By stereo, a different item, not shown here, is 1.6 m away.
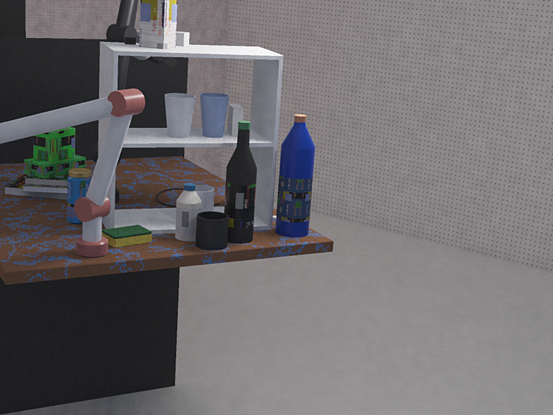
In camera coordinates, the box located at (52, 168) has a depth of 2.65 m.
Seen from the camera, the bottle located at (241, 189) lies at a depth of 2.33 m.
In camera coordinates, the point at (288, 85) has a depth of 6.01 m.
